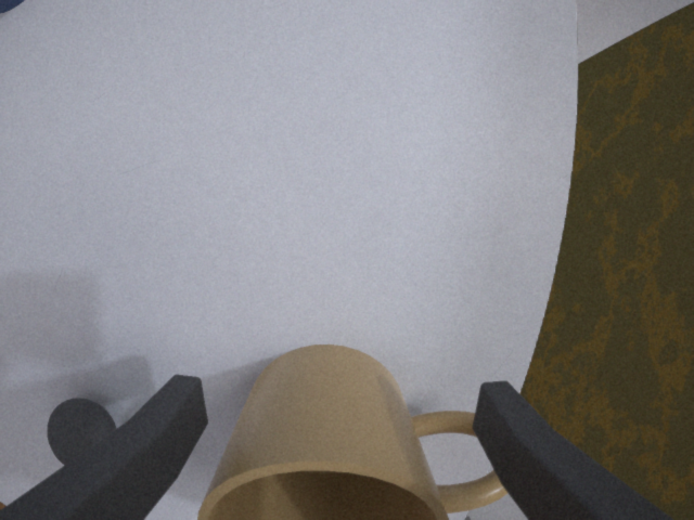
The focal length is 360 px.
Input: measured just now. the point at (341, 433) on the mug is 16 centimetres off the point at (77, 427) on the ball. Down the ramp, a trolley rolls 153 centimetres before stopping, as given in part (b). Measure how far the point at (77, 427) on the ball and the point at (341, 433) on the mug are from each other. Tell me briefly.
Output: Straight line: 16 centimetres.
